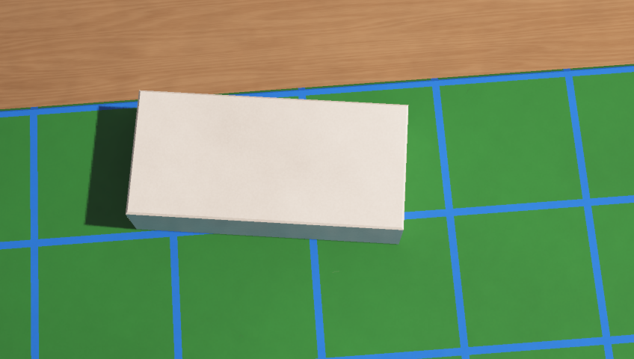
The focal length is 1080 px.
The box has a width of 2.2 inches.
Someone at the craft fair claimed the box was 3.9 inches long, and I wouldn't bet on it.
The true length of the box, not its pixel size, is 4.2 inches.
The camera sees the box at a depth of 16.7 inches.
